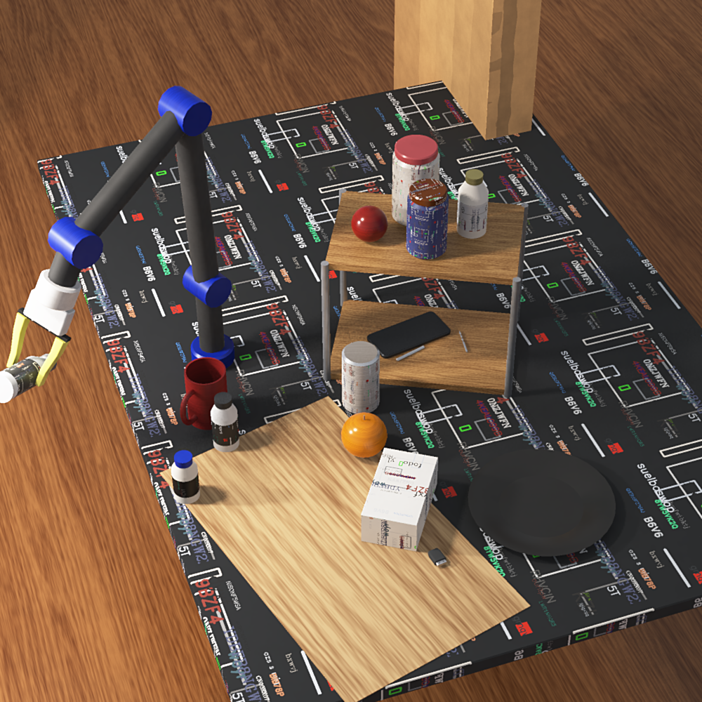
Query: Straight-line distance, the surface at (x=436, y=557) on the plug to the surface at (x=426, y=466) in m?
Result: 0.16 m
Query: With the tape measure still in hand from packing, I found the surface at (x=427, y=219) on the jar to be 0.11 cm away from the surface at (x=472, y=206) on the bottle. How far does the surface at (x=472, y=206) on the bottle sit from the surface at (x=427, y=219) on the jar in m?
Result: It looks closer to 0.11 m, so I'd double-check that 0.11 cm.
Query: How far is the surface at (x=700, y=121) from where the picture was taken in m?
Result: 4.8 m
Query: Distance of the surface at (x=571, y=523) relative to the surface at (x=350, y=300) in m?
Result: 0.67 m
